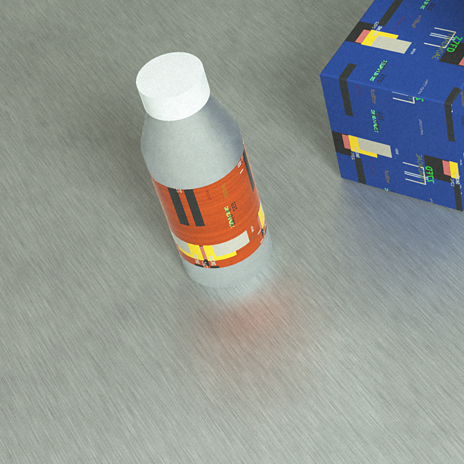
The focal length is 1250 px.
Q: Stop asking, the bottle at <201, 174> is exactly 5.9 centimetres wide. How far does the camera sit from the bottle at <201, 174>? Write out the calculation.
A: True span = 5.9 cm (given)
Edges: (153, 185), (246, 154)
Span in pixels = √((246 − 153)² + (185 − 154)²) = 98 px
Distance from the camera = focal length × true span / span in pixels = 1250 × 5.9 / 98 = 75.3 cm
